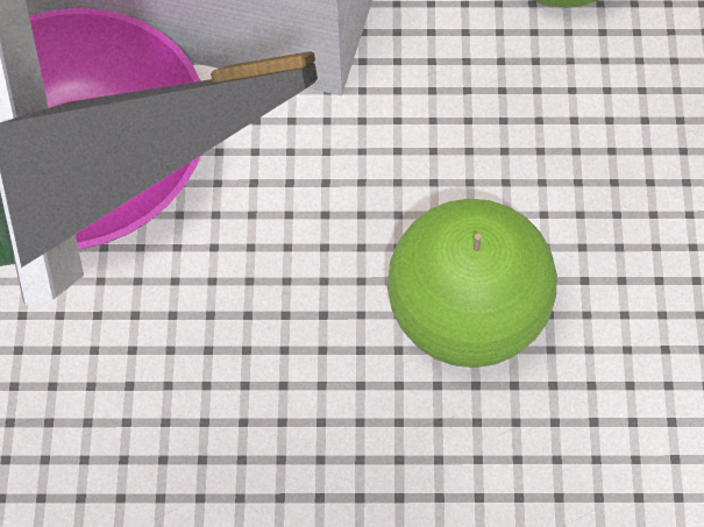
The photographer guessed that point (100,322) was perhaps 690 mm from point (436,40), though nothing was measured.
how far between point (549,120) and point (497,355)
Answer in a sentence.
In the real scene, point (549,120) and point (497,355) are separated by 135 mm, point to point.
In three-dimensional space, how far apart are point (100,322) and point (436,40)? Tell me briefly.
Straight-line distance, point (100,322) to point (436,40): 202 mm.
